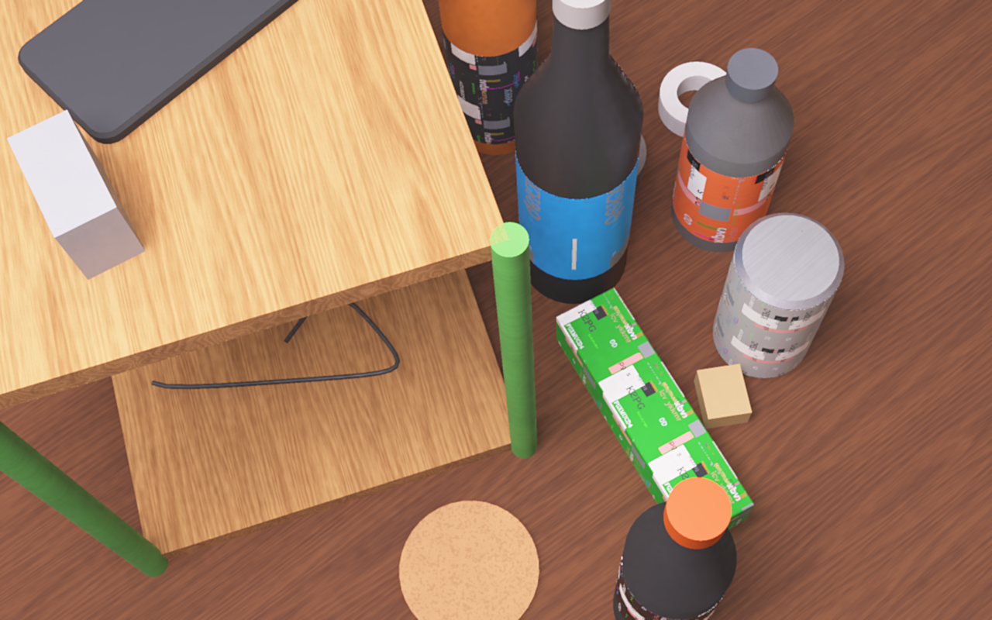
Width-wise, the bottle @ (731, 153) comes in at 6.6cm.
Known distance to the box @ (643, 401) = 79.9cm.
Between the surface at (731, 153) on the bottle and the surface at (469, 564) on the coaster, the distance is 31.1cm.
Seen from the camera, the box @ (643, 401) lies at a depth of 79.9cm.
